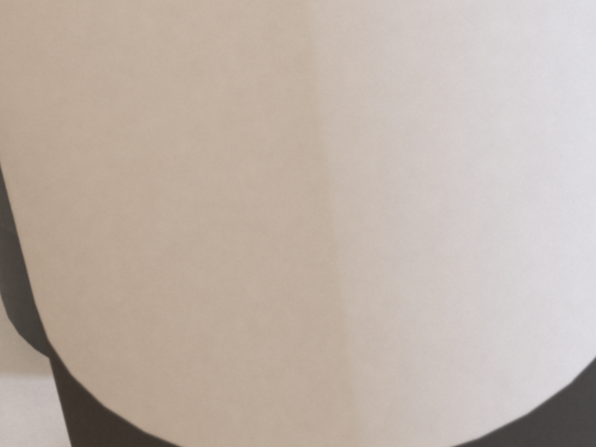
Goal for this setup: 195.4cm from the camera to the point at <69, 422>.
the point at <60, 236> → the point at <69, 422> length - 5cm
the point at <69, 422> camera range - 32.2cm
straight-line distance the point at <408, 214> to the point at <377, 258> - 0.7cm
